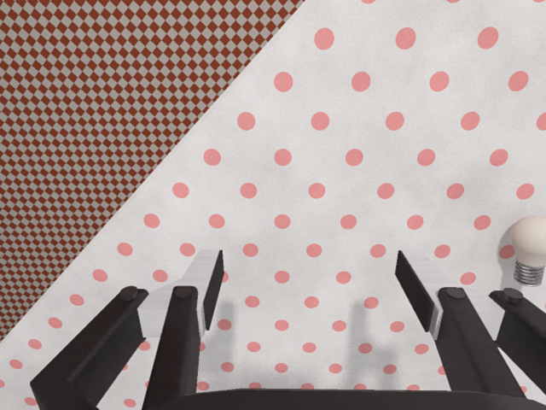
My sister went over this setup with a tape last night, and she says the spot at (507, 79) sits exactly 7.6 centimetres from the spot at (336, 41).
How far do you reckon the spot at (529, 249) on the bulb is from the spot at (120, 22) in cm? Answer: 83.5 centimetres
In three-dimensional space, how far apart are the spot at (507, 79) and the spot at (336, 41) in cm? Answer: 7.6 centimetres
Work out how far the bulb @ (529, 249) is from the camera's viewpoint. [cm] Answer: 16.1 centimetres
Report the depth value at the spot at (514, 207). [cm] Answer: 17.2 centimetres
